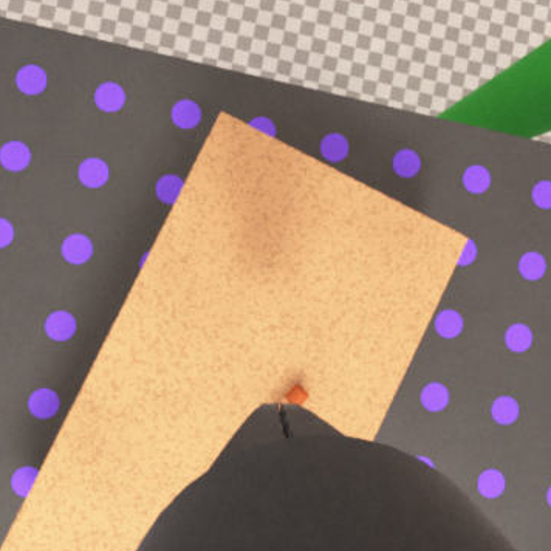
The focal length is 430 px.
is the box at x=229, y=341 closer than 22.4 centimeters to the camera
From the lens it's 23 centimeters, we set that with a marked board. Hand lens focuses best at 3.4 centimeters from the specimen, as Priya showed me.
nope

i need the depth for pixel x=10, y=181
27.5 centimeters.

